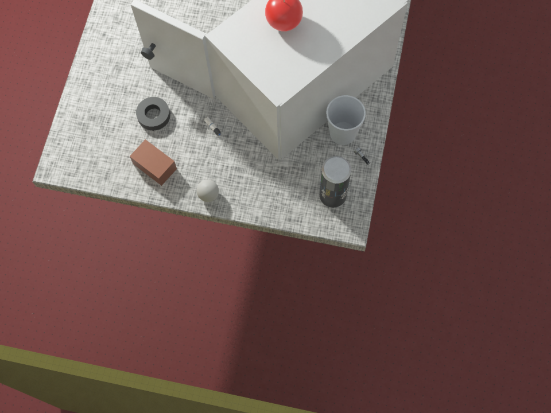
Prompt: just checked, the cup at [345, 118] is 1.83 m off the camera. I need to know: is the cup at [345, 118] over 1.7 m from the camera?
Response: yes

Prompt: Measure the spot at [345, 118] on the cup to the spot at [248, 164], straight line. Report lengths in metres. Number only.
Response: 0.24

